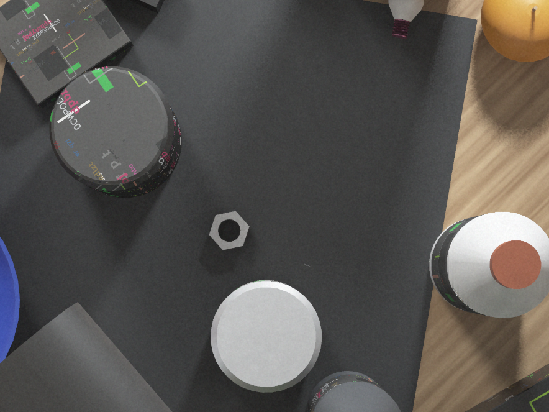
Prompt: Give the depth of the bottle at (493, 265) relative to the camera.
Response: 107.4 centimeters

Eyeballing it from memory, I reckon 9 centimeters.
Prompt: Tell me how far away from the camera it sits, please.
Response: 107.4 centimeters

